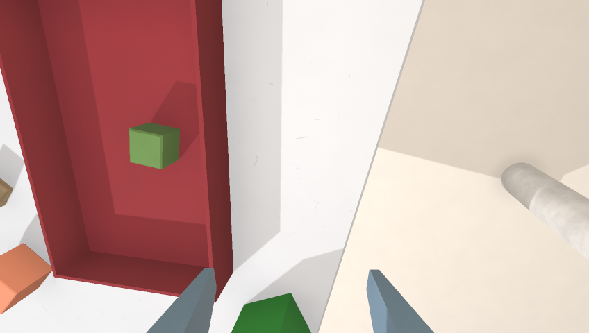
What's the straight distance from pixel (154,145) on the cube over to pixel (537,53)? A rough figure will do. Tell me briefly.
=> ~91 cm
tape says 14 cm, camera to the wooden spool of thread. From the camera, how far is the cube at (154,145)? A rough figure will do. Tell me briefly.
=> The cube at (154,145) sits about 26 cm away.
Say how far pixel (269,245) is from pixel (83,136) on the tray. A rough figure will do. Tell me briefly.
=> Around 21 cm.
